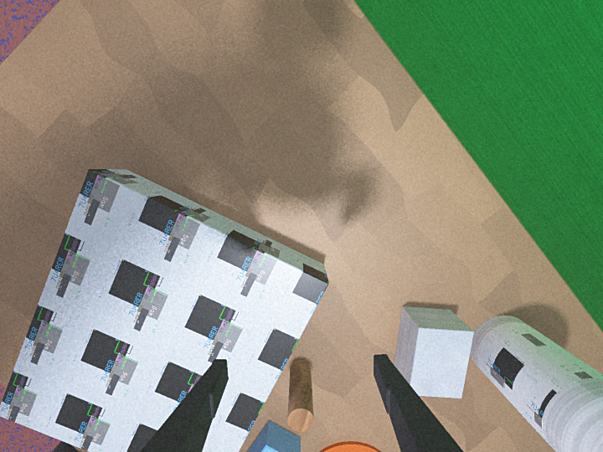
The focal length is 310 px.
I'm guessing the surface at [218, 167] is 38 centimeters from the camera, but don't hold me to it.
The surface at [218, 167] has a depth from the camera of 29.2 centimeters.
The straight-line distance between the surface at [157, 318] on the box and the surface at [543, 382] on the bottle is 31 centimeters.
